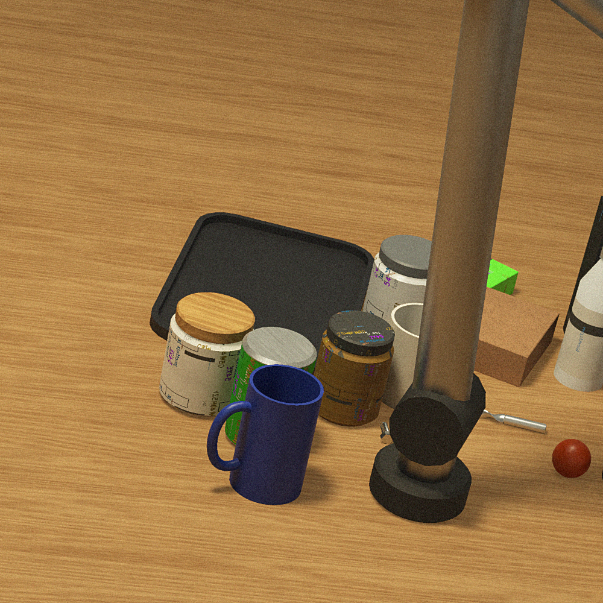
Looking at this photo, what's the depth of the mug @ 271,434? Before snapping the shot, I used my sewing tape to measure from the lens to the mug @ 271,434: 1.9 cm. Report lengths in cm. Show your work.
1.9 cm can't be right, so I'll go by the picture.
Physical size ≈ 9.8 cm
Edge pixels: (213, 420), (312, 443)
Apparent size = √((312 − 213)² + (443 − 420)²) = 102 px
Focal length ≈ 1980 px
Depth = focal length × physical size / apparent size = 1980 × 9.8 / 102 = 190.2 cm
